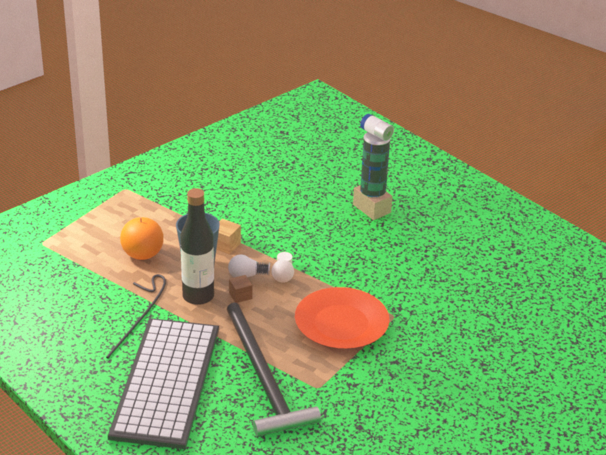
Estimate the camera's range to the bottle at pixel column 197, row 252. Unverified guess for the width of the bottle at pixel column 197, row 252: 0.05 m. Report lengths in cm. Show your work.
True size ≈ 5.9 cm
Edges: (180, 246), (213, 246)
Apparent size = 213 - 180 = 33 px
Focal length ≈ 1270 px
Distance from the camera = focal length × true size / apparent size = 1270 × 5.9 / 33 = 227.1 cm
